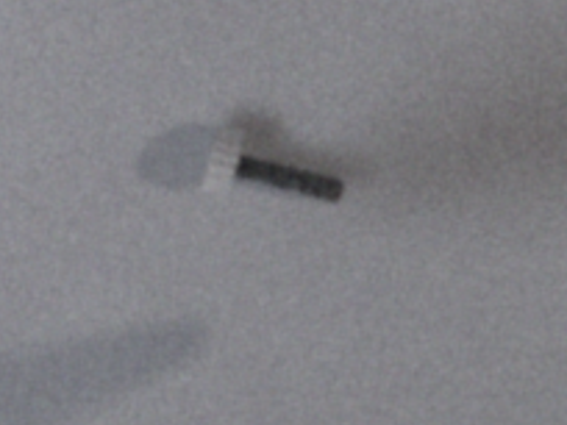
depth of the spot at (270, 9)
203 mm.
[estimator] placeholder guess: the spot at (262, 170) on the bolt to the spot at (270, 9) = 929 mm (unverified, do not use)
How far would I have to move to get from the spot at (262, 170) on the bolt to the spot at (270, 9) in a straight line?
33 mm.
